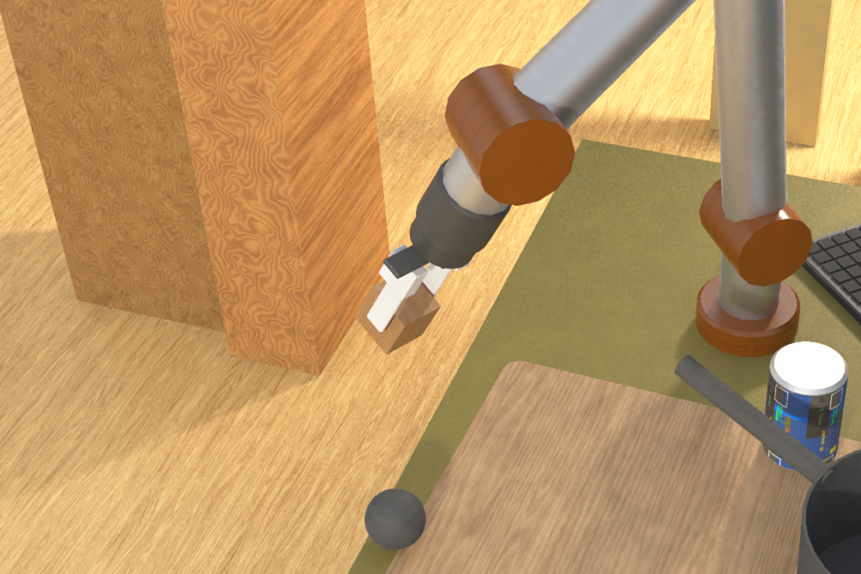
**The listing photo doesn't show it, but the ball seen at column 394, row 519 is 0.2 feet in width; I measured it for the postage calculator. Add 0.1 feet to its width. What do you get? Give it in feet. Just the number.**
0.3

